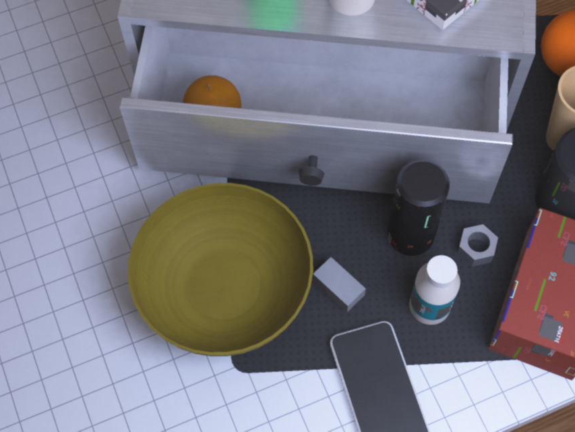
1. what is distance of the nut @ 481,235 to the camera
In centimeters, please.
110.2
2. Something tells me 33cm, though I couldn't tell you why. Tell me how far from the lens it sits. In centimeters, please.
110.2
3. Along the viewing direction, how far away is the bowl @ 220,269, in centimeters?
109.8
